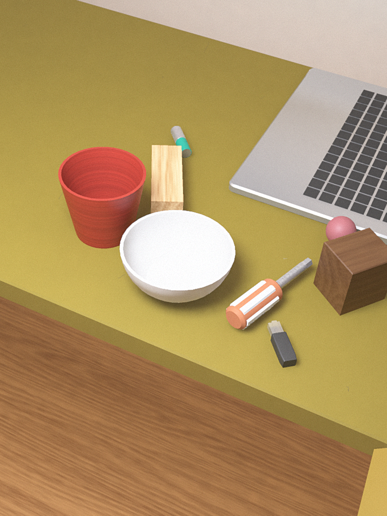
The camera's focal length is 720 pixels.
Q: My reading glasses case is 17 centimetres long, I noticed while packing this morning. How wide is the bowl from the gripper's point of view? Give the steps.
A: Depth ≈ 70.1 cm
Endpoints: (121, 256), (234, 256)
Apparent size = 234 - 121 = 113 px
True size = depth × apparent size / focal length = 70.1 × 113 / 720 = 11.0 cm
